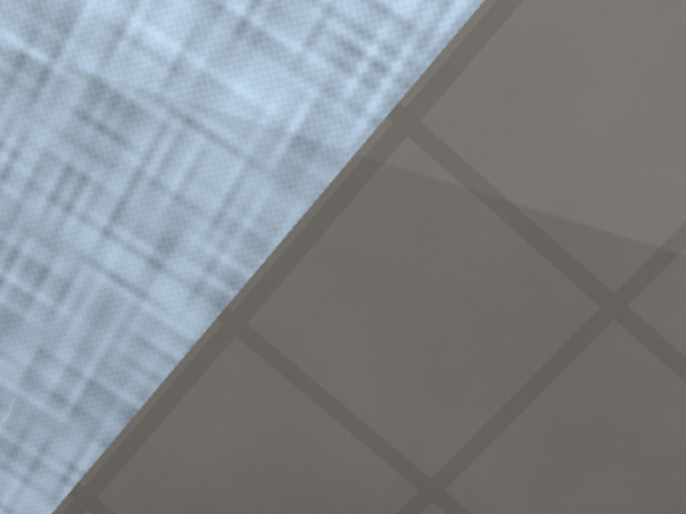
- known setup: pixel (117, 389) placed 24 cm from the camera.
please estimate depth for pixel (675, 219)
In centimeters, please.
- ~21 cm
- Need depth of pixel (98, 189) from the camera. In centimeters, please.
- ~23 cm
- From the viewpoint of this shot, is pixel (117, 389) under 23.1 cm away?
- no
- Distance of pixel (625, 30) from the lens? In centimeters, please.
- ~20.4 cm
